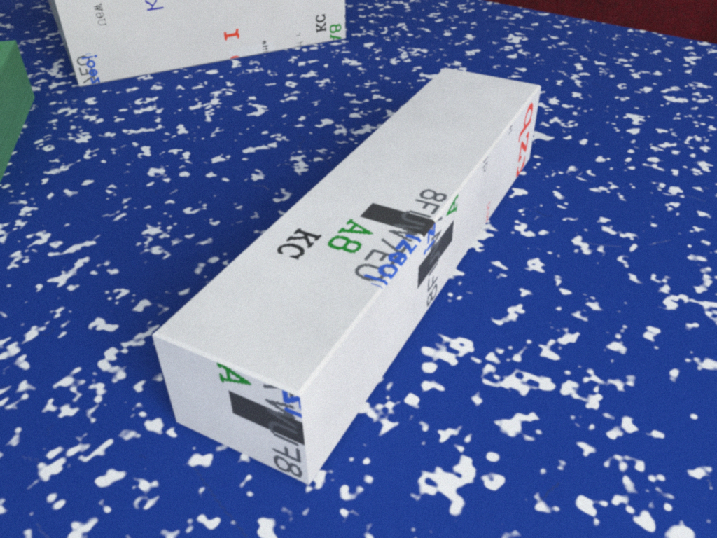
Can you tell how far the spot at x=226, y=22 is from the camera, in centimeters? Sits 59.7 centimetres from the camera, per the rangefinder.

Based on your figure, 59.7 centimetres.

